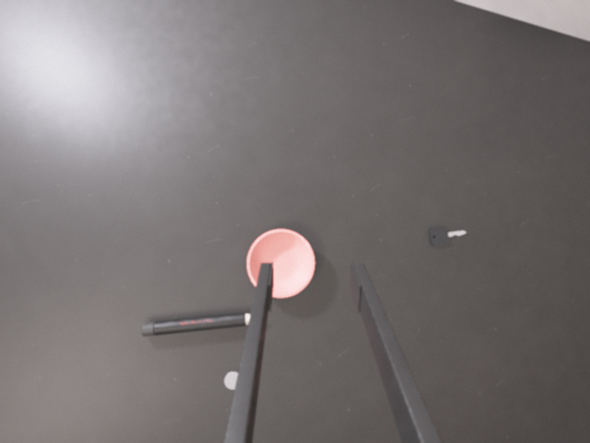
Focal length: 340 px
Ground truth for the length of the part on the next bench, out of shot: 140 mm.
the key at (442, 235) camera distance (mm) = 464
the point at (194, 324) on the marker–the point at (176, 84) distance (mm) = 302
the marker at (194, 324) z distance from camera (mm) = 406
